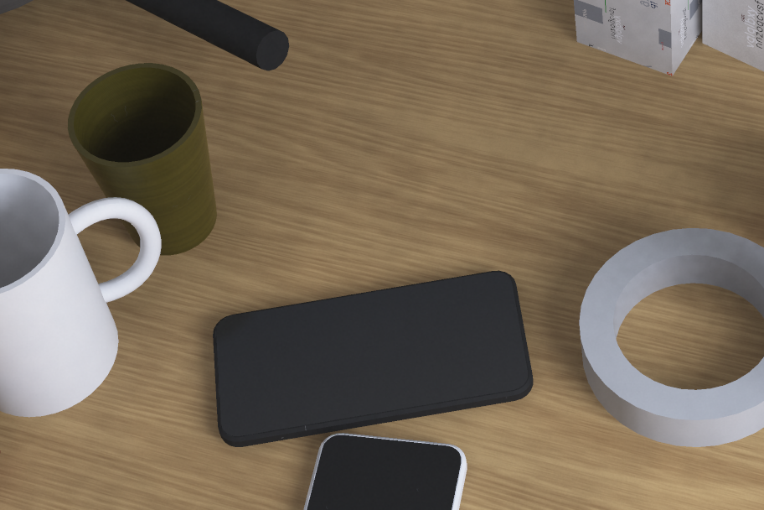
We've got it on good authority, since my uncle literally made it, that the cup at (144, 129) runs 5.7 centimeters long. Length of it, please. 5.7 centimeters.
